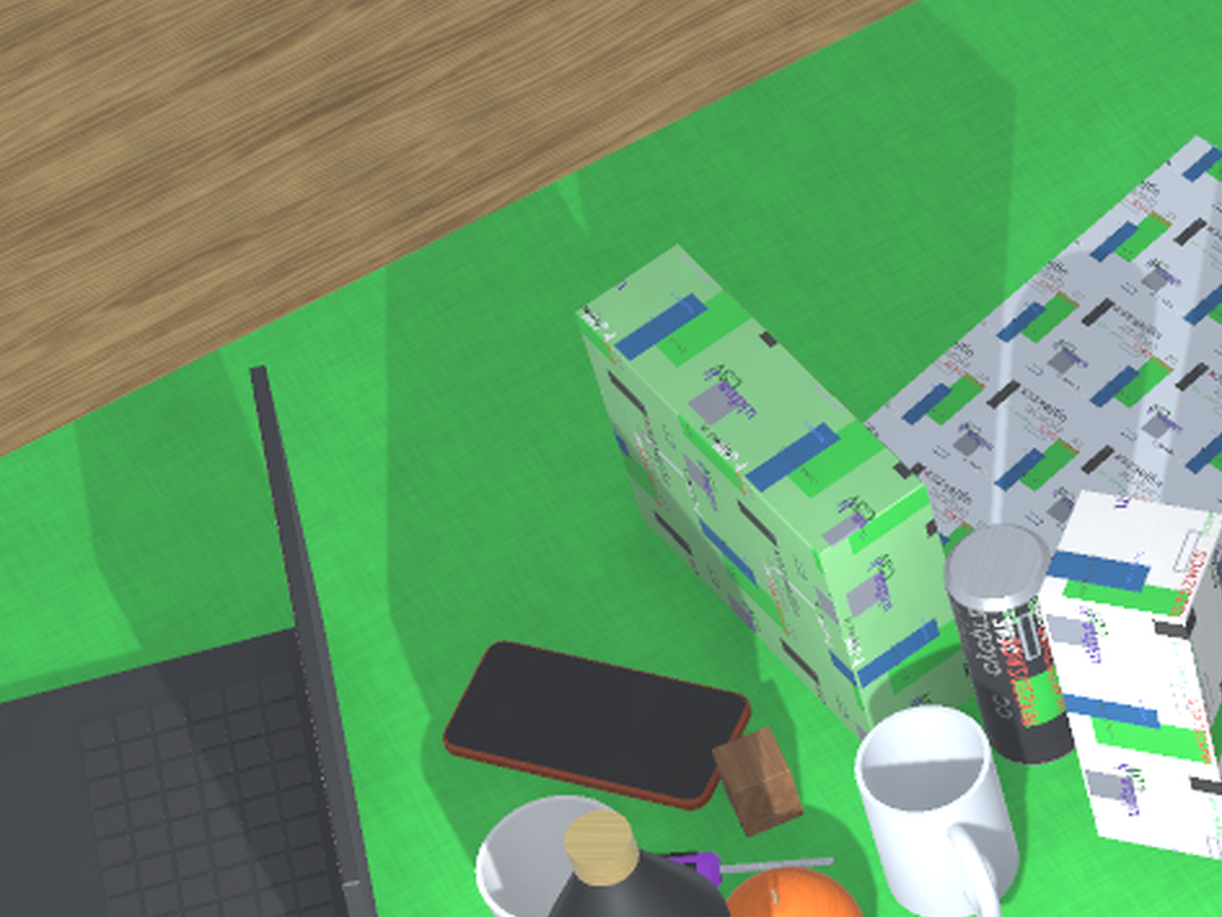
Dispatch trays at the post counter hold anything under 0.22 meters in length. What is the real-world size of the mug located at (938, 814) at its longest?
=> Approx. 0.1 meters
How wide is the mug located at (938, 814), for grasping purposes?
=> Approx. 0.06 meters
